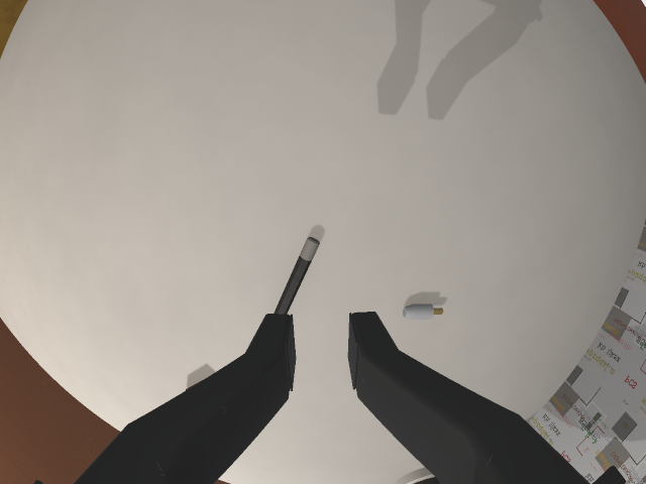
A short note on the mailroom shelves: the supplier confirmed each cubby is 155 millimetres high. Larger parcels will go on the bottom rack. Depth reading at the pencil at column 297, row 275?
174 millimetres.
